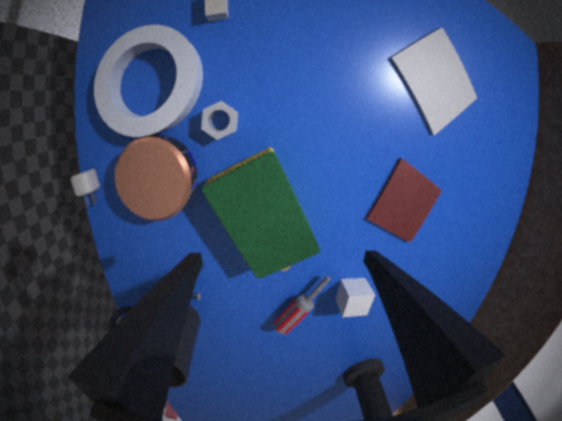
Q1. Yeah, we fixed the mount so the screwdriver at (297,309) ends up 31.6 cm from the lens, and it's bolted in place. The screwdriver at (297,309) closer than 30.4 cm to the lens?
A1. No.

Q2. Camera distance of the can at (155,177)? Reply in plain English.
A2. The camera is 22.1 cm from the can at (155,177).

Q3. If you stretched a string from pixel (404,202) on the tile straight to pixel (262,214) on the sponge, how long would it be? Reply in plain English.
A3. I get 19.2 cm.

